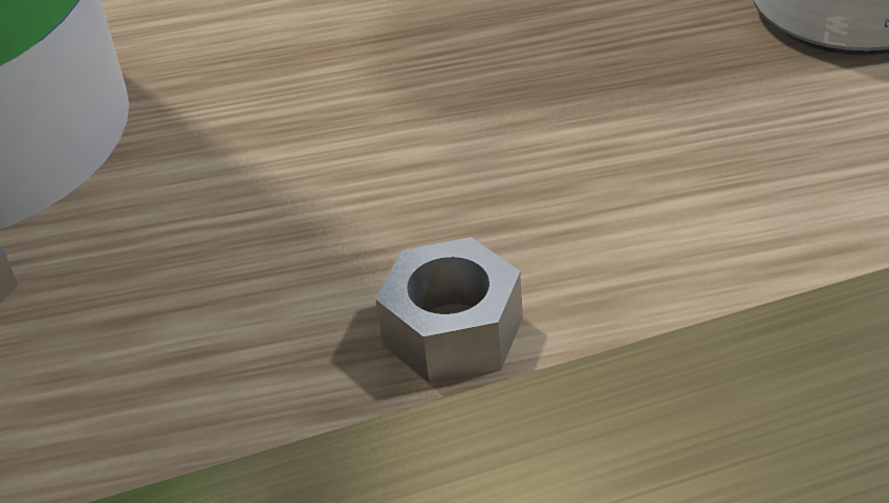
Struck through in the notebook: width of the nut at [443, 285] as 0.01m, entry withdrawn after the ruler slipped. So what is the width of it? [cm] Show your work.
Distance ≈ 27.5 cm
Edge pixels: (379, 323), (522, 296)
Span in pixels = √((522 − 379)² + (323 − 296)²) = 146 px
Focal length ≈ 1370 px
Real span = distance × span in pixels / focal length = 27.5 × 146 / 1370 = 2.9 cm
